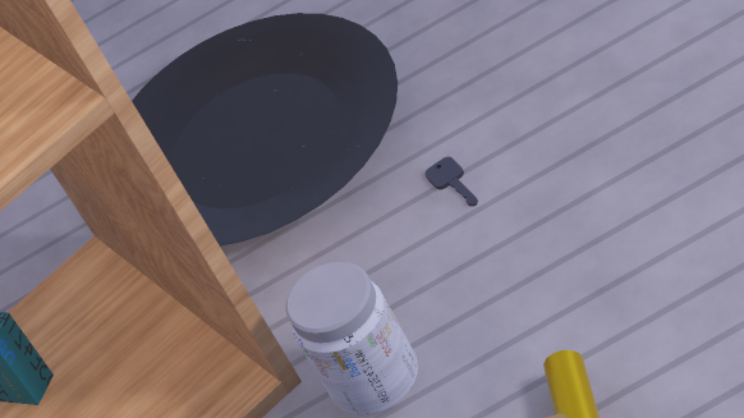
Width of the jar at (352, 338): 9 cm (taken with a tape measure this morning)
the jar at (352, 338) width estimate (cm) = 9
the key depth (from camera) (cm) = 214
